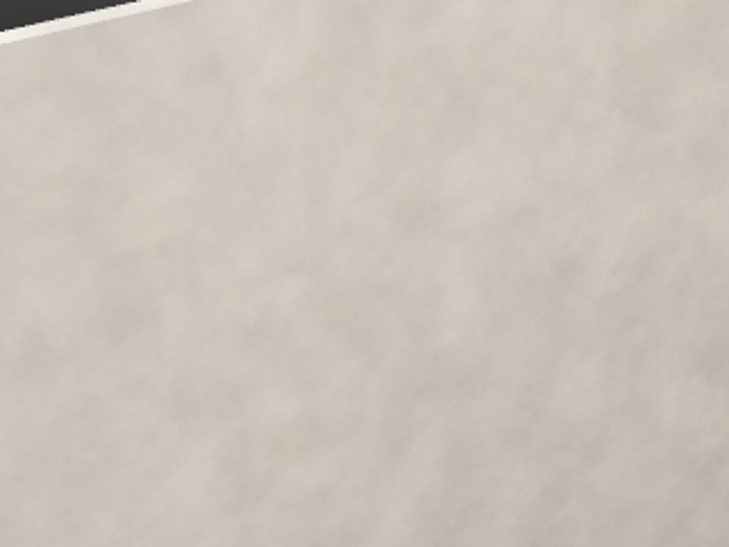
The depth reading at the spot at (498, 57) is 112.2 cm.
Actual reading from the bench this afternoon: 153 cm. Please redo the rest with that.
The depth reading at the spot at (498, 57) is 153 cm.
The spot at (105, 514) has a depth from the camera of 152.9 cm.
